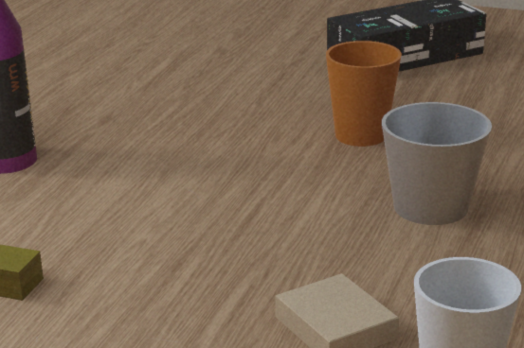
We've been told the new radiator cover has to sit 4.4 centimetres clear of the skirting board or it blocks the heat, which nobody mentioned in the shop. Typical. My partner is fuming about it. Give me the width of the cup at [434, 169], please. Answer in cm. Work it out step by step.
Distance from the camera ≈ 98.4 cm
Opposite edges: (388, 163), (480, 163)
Span in the image = 480 − 388 = 92 px
Focal length ≈ 1180 px
True span = distance from the camera × span in the image ÷ focal length = 98.4 × 92 ÷ 1180 = 7.7 cm
